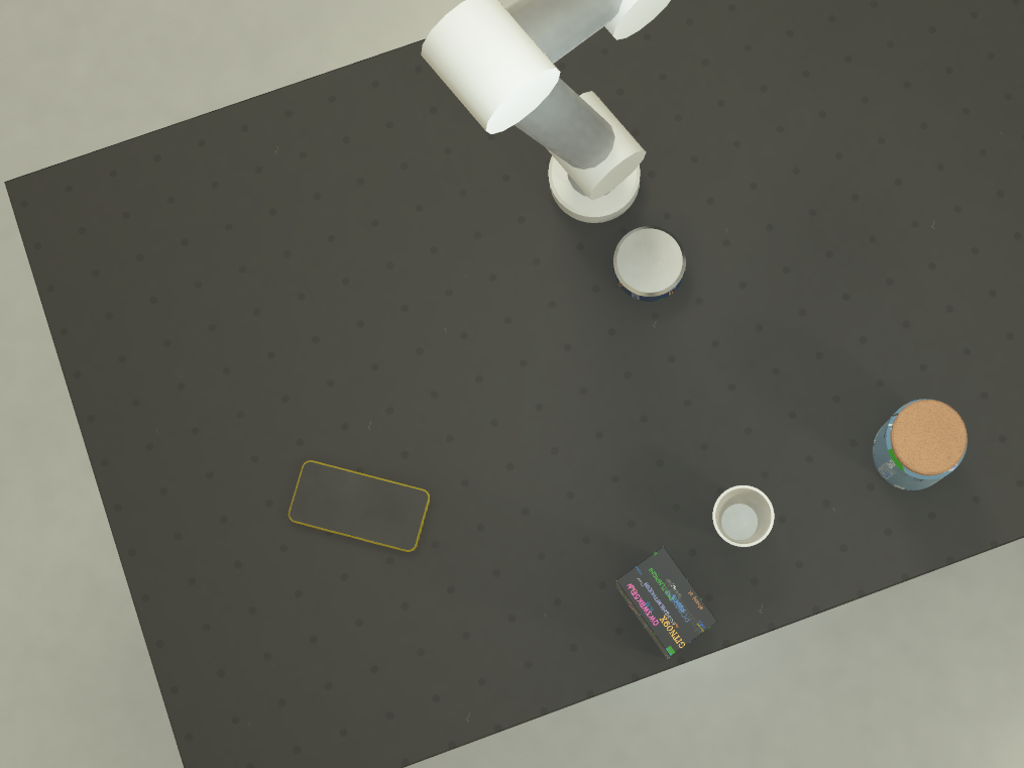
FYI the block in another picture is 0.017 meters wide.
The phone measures 0.07 meters across.
